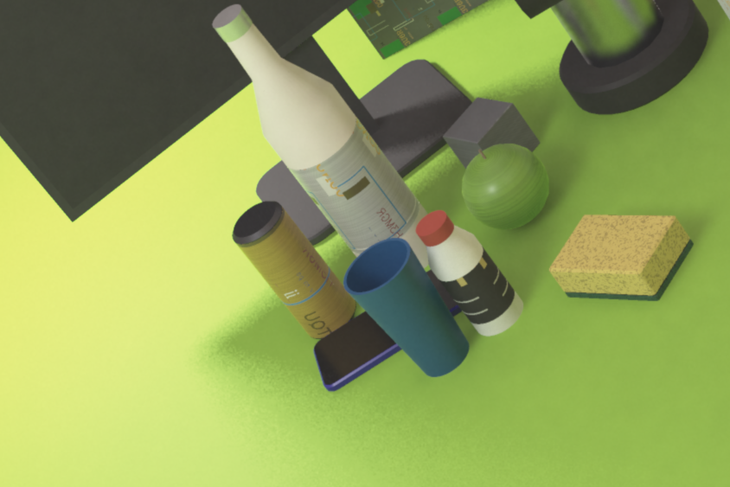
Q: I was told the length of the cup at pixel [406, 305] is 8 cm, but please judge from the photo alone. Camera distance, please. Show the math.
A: Actual span ≈ 12.5 cm
Edges: (363, 251), (464, 358)
Apparent span = √((464 - 363)² + (358 - 251)²) = 147 px
Focal length ≈ 2520 px
Depth = focal length · actual span / apparent span = 2520 · 12.5 / 147 = 214.3 cm
